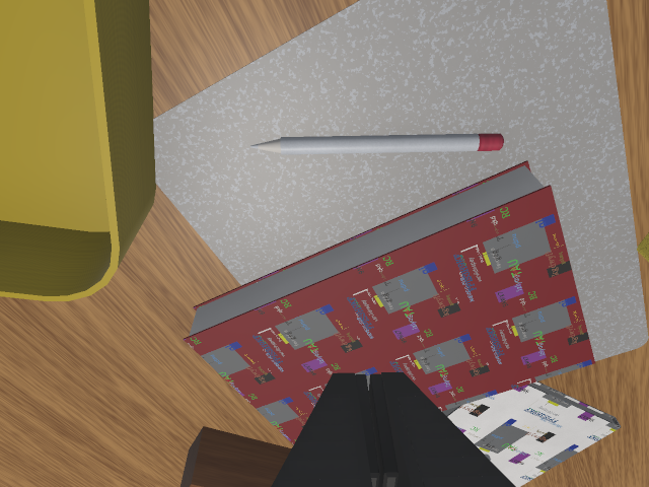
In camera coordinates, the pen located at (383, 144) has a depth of 205 mm.
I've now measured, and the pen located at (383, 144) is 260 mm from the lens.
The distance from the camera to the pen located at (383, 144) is 260 mm.
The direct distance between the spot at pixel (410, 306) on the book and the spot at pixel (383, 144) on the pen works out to 113 mm.
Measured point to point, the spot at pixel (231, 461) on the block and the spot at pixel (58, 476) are 215 mm apart.
